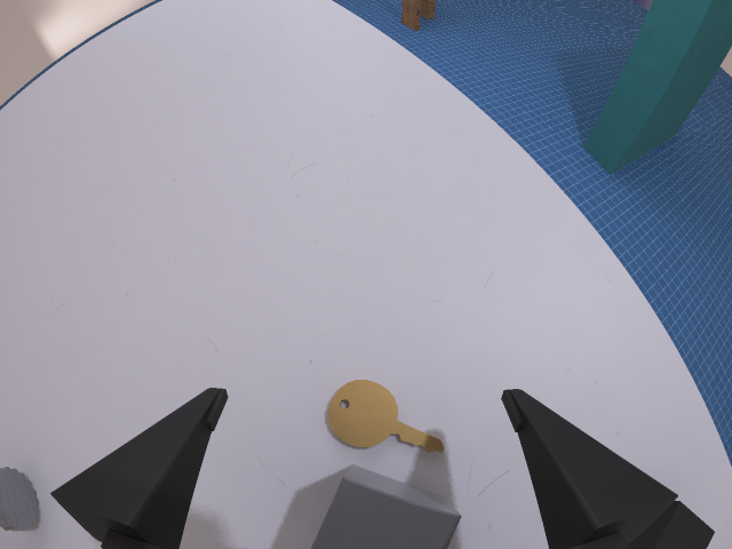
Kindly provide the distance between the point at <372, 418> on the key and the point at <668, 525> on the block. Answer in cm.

14.2 cm.

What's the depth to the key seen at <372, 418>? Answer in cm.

13.5 cm.

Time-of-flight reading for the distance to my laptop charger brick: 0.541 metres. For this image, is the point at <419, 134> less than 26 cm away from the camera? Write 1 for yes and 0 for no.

1

